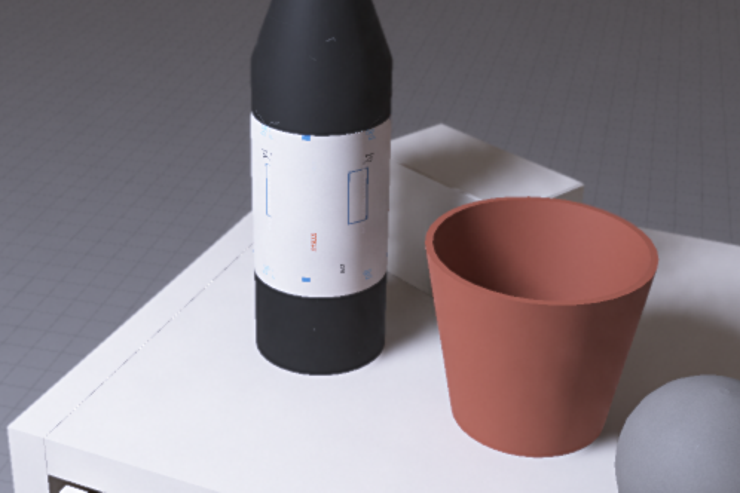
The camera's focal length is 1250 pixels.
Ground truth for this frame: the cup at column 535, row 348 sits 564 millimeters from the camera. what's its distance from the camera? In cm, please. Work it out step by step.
Distance from the camera: about 56.4 cm, as given
Answer: 56.4 cm
